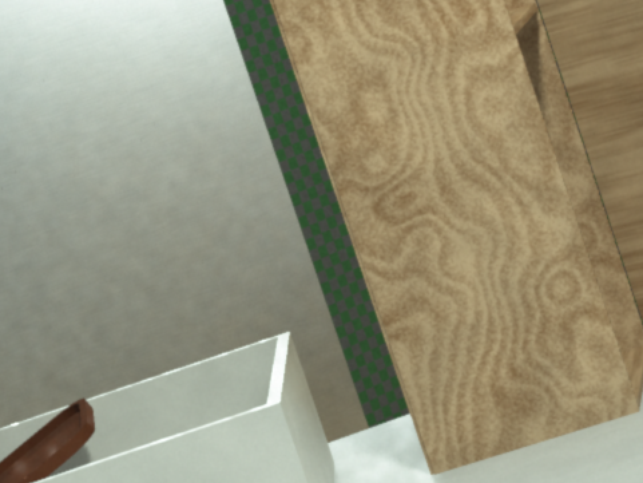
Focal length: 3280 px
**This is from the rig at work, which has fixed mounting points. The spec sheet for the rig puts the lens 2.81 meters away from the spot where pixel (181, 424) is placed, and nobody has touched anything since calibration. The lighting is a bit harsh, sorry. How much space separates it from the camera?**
2.81 meters.

